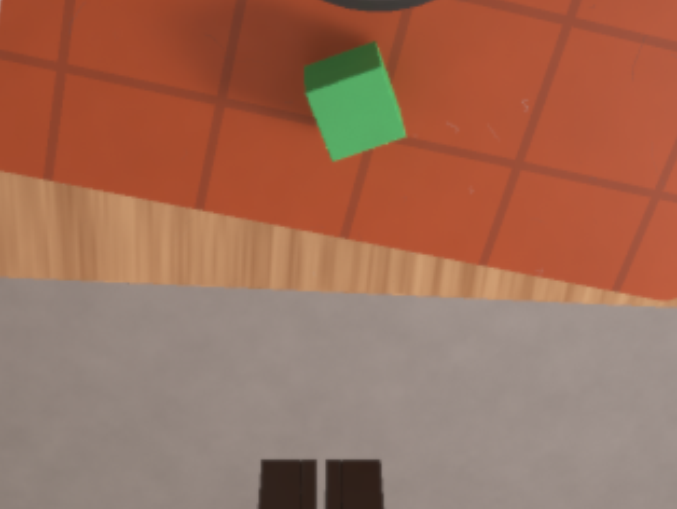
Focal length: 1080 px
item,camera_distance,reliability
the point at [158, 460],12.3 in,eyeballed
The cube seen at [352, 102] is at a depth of 14.5 in.
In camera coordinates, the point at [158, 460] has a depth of 60.3 in.
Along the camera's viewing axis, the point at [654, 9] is 15.1 in out.
